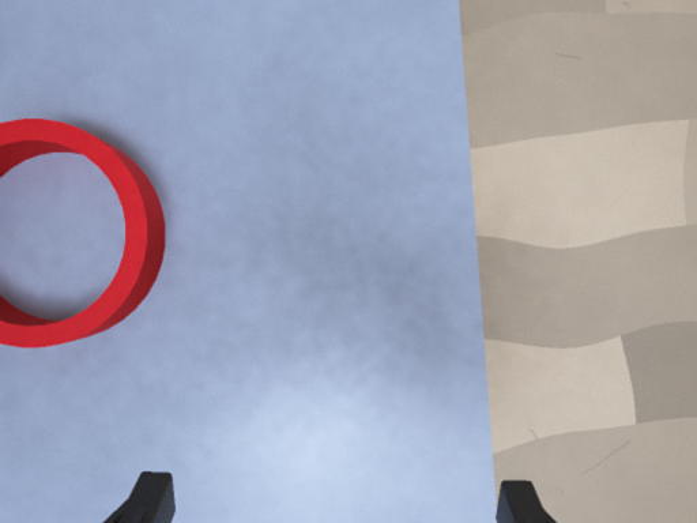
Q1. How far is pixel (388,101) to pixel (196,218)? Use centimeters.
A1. 10.2cm.

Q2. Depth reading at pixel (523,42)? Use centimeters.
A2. 25.7cm.

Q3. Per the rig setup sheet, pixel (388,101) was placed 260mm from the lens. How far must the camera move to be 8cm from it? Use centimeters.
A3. 18cm.

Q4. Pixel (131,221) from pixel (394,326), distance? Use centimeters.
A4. 12.3cm.

